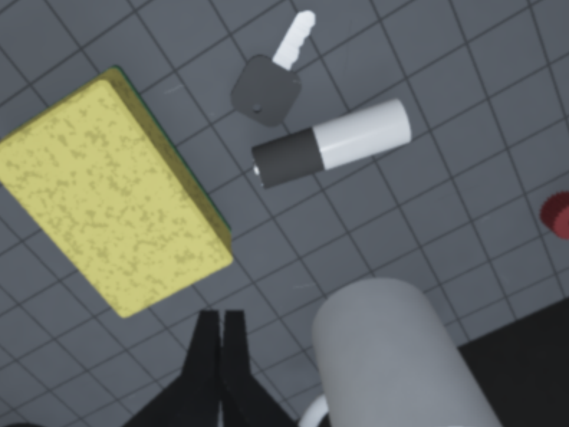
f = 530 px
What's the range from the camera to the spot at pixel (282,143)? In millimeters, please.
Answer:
About 241 mm.
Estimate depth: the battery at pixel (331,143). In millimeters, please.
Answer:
About 238 mm.
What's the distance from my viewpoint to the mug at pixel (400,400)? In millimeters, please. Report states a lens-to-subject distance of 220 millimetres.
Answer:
220 mm.
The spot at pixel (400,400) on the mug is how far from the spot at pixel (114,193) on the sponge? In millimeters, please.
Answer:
About 148 mm.
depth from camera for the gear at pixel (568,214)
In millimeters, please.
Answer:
About 273 mm.
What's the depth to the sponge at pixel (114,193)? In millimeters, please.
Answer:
About 222 mm.
